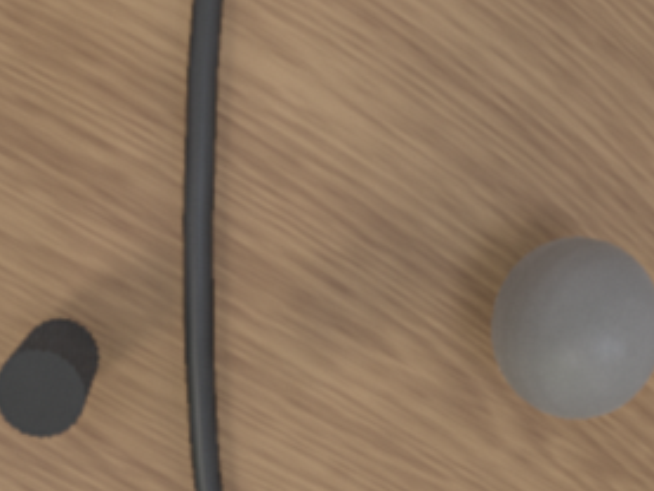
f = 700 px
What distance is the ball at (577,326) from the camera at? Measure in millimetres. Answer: ~132 millimeters
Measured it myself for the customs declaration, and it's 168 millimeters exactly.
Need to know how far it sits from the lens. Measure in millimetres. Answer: 168 millimeters
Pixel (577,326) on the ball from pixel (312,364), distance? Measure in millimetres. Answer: ~77 millimeters
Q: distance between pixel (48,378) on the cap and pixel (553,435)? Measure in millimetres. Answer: ~163 millimeters
